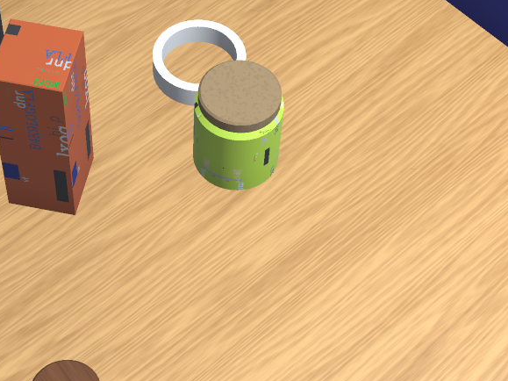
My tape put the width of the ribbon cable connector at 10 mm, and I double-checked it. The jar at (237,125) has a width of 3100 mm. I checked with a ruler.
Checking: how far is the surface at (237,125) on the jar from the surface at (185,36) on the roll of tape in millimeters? 212 mm
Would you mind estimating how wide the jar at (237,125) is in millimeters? It looks closer to 80 mm, so I'd double-check that 3100 mm.
